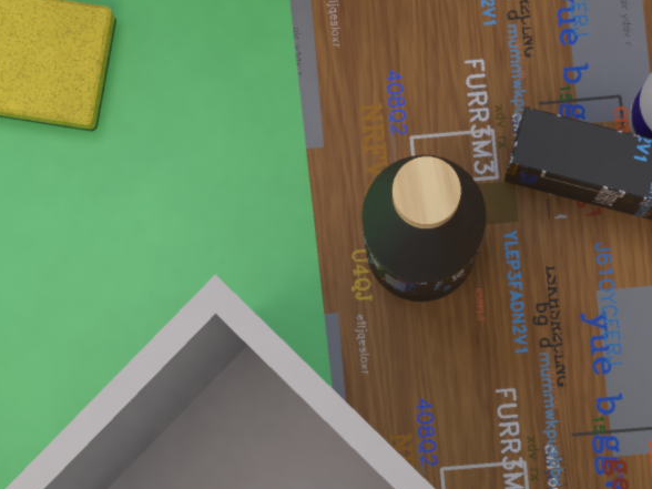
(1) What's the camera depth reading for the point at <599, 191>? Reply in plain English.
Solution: 1.144 metres.
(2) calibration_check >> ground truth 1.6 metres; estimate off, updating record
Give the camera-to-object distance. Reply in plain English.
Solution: The camera is 1.6 metres from the point at <599, 191>.
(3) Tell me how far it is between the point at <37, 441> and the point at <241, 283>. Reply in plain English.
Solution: It comes to 0.197 metres.
